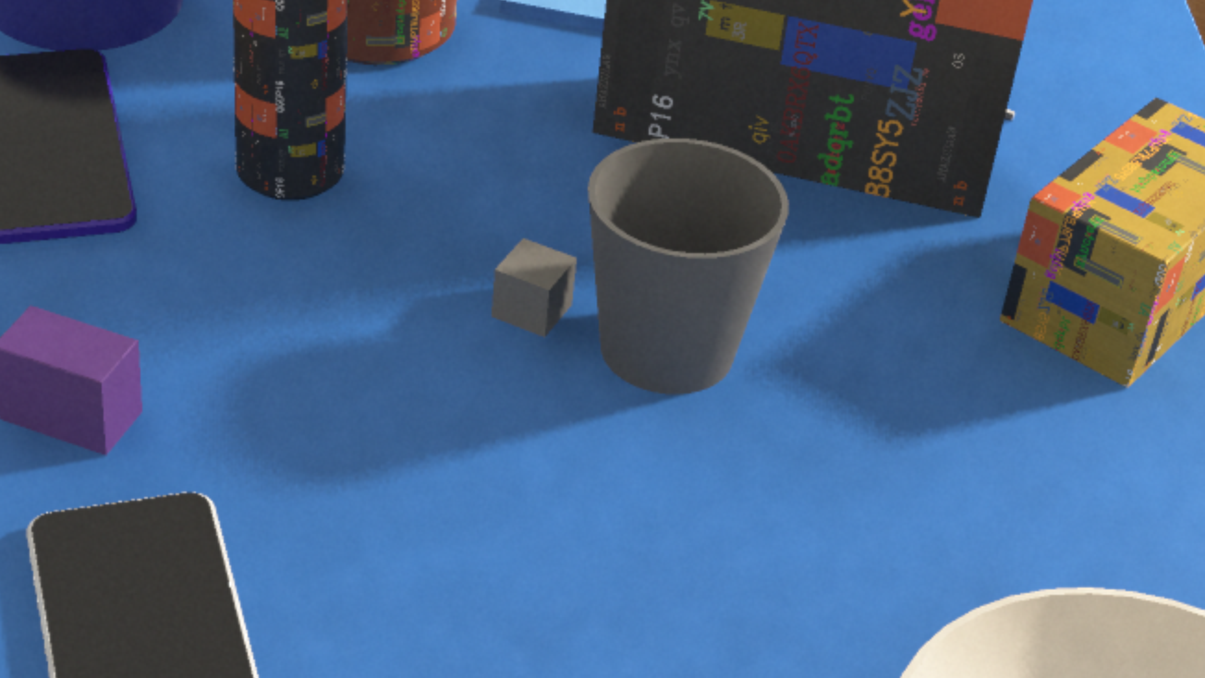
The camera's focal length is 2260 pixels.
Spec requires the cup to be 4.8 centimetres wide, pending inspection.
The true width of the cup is 7.4 centimetres.
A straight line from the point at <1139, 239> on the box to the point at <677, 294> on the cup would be 20.8 centimetres long.
